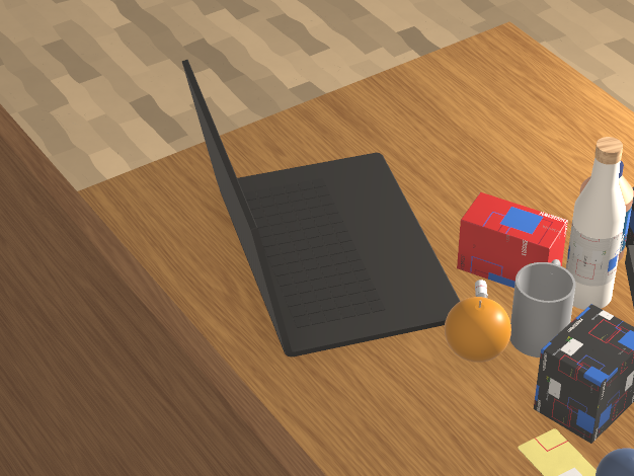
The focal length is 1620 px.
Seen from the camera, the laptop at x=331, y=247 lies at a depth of 204 cm.
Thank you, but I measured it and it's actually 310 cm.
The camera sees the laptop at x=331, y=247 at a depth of 310 cm.
